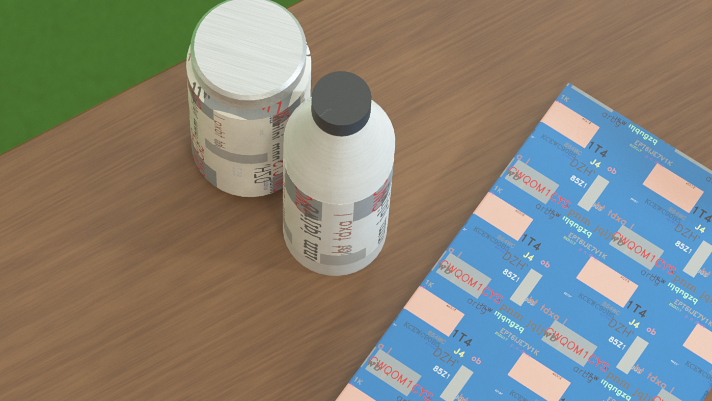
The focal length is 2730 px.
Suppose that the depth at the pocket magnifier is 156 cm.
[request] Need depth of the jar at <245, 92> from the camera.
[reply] 140 cm
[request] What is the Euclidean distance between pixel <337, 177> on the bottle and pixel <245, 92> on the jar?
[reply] 7 cm
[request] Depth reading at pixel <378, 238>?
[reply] 148 cm
